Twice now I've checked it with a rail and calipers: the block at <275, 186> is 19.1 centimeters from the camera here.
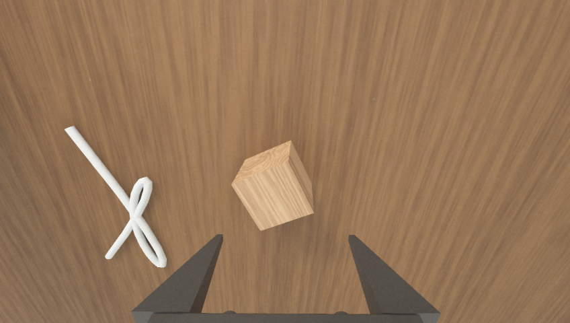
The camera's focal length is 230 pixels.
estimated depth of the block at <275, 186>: 19.1 centimeters
